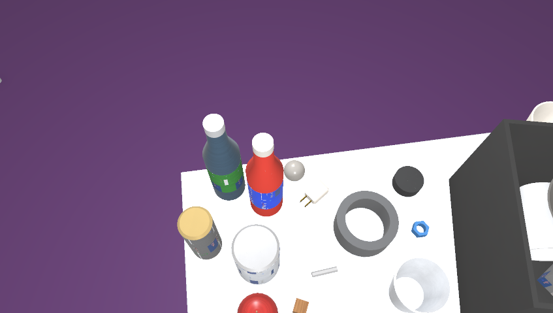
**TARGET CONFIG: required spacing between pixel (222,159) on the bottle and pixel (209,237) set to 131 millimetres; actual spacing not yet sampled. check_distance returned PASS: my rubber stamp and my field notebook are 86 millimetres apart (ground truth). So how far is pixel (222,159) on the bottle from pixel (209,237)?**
120 millimetres

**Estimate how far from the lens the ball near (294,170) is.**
781 millimetres

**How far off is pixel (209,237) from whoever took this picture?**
653 millimetres

